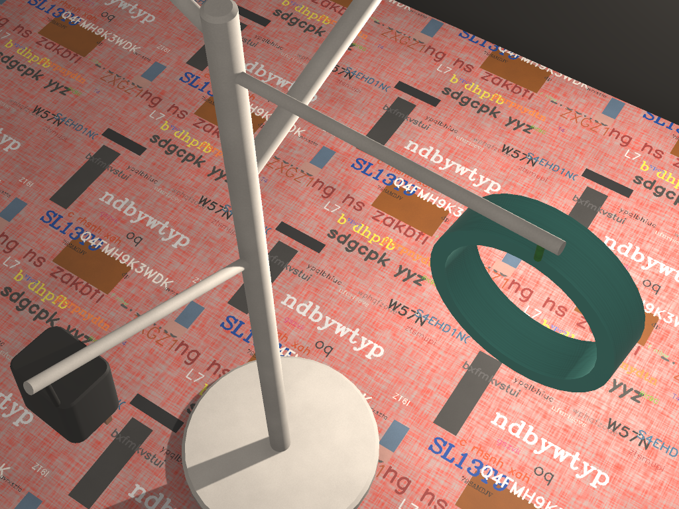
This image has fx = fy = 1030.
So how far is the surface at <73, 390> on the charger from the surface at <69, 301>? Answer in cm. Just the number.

40.4

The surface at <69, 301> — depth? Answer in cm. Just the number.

88.1

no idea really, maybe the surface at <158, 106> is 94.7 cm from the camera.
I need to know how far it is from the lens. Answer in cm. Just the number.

100.3

